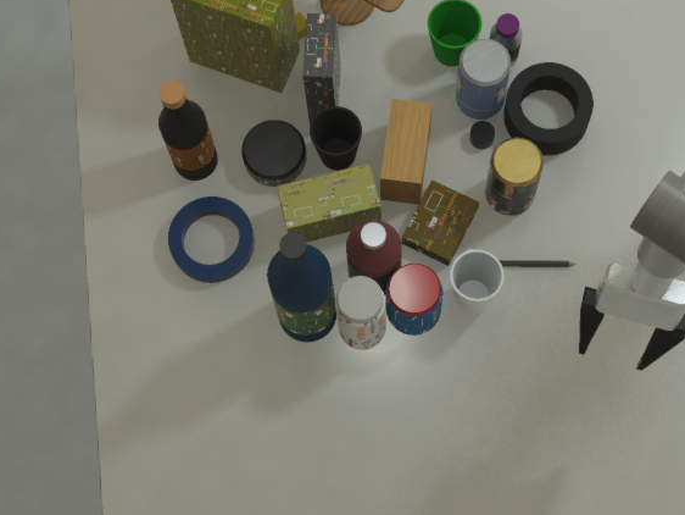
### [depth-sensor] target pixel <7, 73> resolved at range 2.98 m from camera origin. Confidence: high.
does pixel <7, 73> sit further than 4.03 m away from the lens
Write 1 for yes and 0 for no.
0

